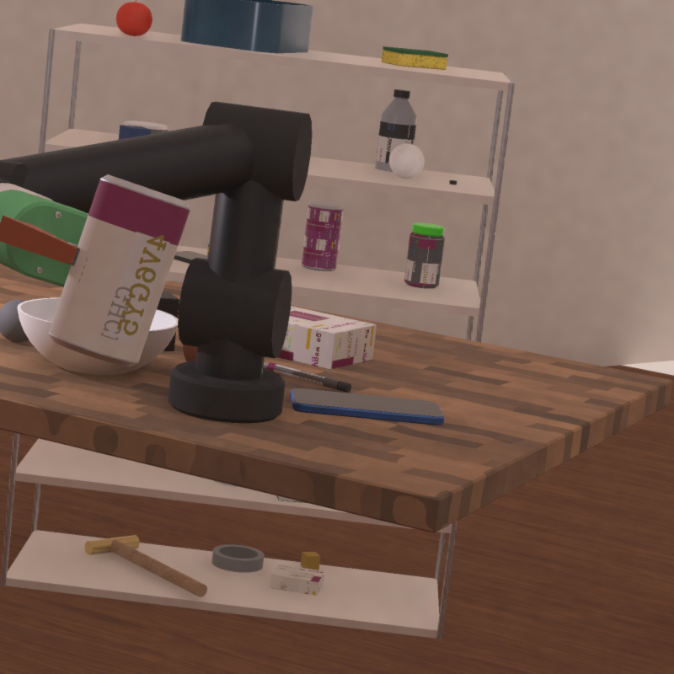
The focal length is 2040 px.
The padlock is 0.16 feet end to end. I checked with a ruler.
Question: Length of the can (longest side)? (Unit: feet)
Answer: 0.4 feet

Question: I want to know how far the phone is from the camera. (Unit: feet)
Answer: 6.3 feet

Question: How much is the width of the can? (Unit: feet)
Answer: 0.2 feet

